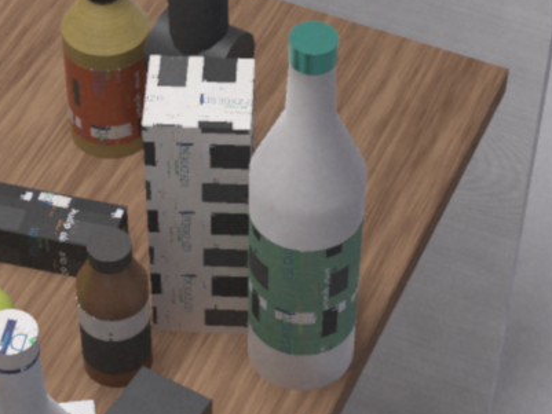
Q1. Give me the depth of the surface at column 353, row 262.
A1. 1.27 metres

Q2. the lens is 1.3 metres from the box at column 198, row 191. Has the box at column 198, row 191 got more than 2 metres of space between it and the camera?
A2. no

